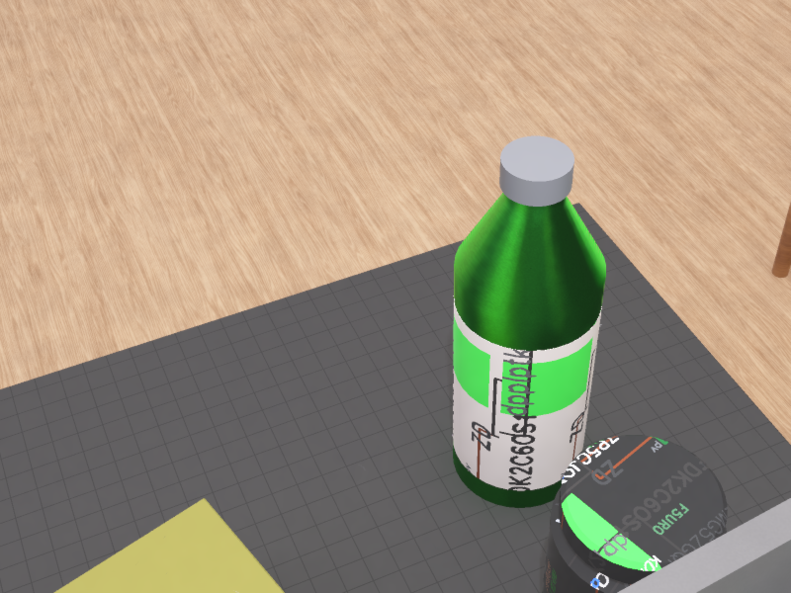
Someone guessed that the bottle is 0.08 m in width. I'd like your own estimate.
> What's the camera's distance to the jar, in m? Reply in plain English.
The camera is 0.454 m from the jar.
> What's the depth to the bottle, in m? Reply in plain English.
It's roughly 0.494 m from the lens.
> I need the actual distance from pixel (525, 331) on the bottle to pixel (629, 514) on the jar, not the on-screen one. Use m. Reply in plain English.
It's about 0.089 m.
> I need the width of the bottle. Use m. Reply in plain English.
Somewhere near 0.065 m.
